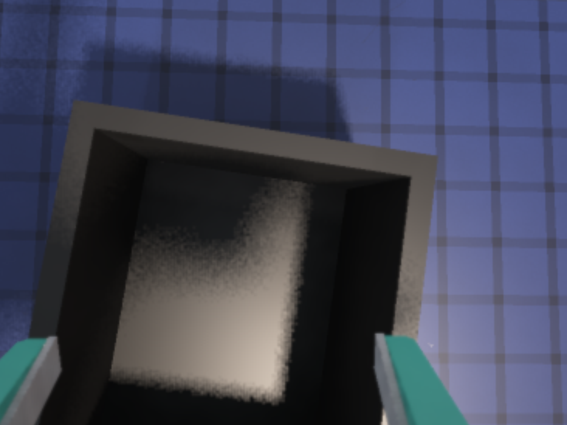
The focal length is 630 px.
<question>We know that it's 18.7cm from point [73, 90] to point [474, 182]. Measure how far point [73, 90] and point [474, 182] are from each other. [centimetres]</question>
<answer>18.7</answer>
